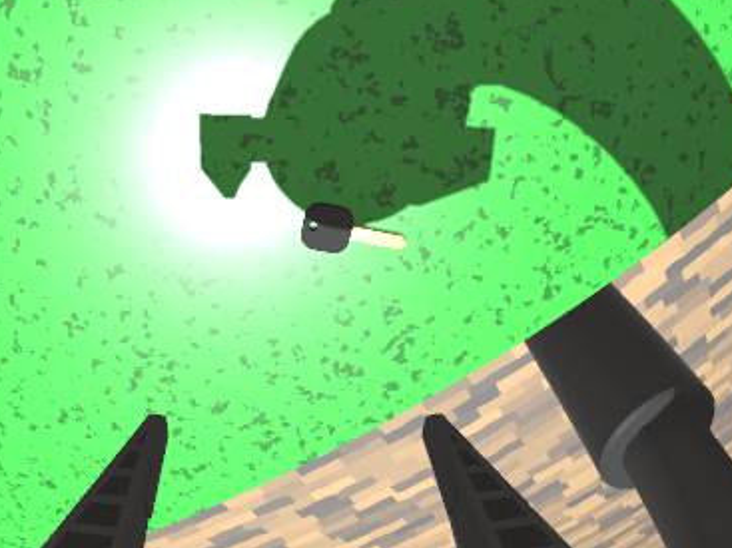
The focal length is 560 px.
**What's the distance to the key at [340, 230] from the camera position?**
9.7in

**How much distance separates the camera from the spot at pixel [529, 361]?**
53in

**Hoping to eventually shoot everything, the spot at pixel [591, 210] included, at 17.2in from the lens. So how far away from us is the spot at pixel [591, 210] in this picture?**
10.3in

